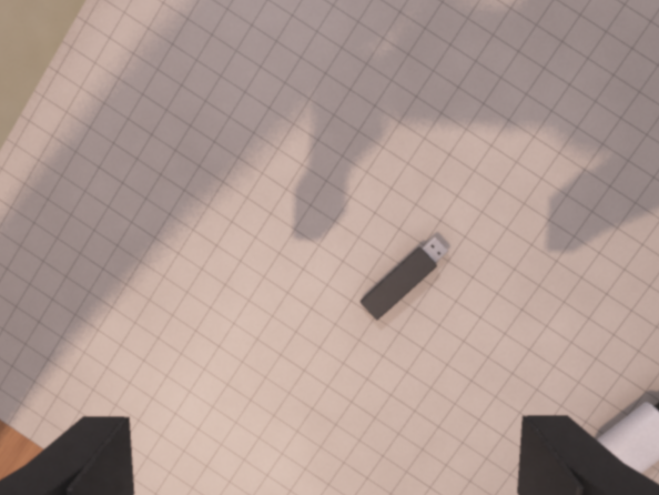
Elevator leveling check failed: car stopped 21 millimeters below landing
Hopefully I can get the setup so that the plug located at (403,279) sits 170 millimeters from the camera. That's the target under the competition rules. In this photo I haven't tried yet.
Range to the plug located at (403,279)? Maybe 201 millimeters.
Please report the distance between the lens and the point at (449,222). About 205 millimeters.
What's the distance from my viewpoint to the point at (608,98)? 197 millimeters from the camera.
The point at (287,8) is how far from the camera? 203 millimeters, roughly.
